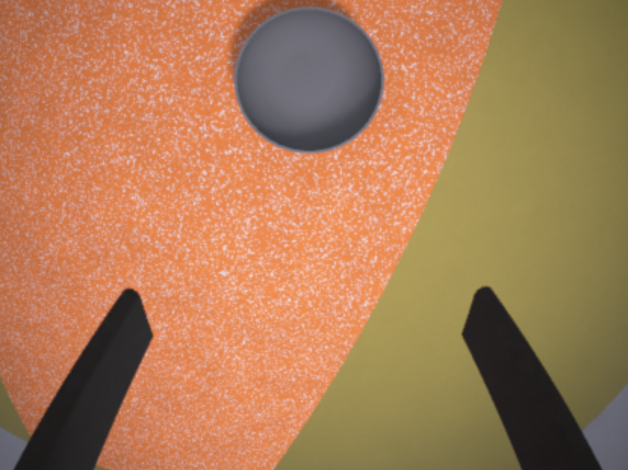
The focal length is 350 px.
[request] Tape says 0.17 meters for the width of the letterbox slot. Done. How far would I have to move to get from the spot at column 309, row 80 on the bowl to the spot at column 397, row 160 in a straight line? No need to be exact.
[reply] 0.14 meters
